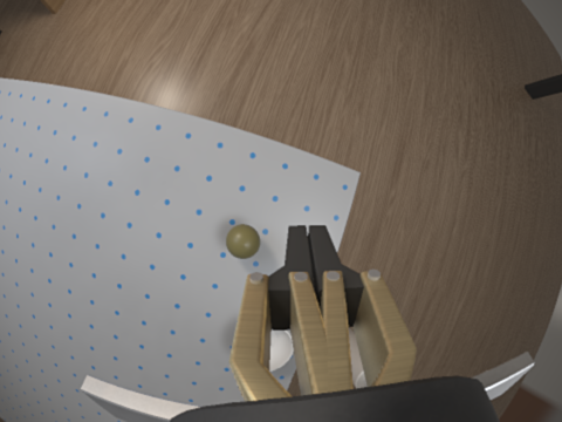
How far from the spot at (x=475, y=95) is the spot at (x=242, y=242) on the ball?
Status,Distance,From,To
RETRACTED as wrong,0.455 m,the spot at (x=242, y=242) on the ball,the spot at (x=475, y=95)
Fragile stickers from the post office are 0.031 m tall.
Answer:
Close to 1.905 m.
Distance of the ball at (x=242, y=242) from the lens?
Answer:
Depth: 0.373 m.
